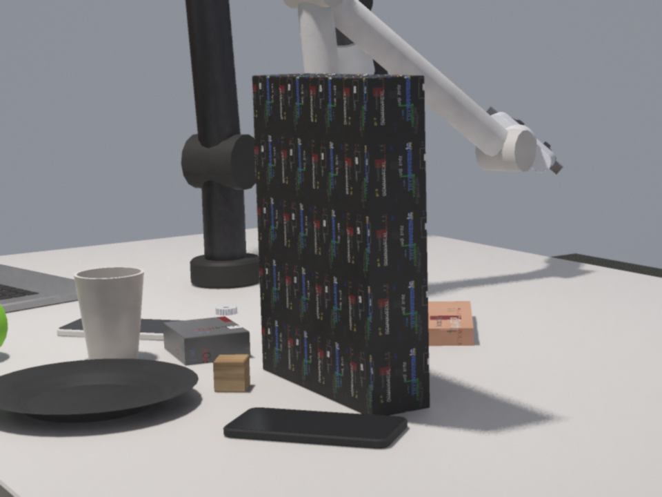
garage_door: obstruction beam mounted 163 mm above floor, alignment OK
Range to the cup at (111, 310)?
roughly 1361 mm

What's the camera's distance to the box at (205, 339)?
roughly 1373 mm

